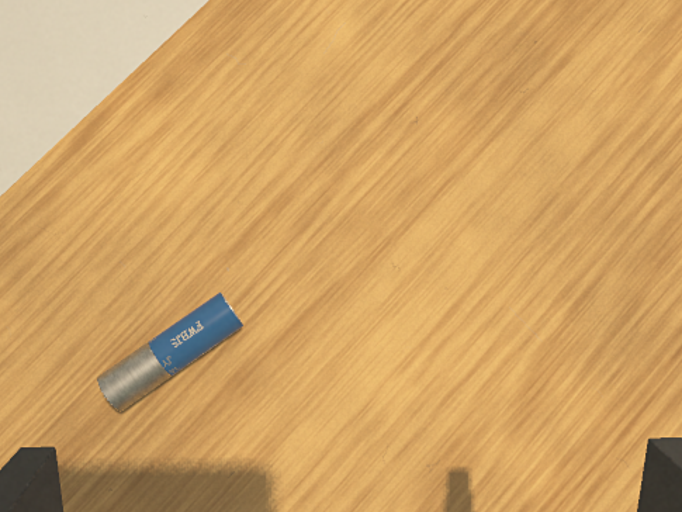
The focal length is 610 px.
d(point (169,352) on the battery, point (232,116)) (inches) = 3.6
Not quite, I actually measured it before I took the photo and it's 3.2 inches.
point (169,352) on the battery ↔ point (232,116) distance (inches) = 3.2
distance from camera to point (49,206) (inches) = 7.6
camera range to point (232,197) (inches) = 7.8
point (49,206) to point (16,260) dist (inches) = 0.8
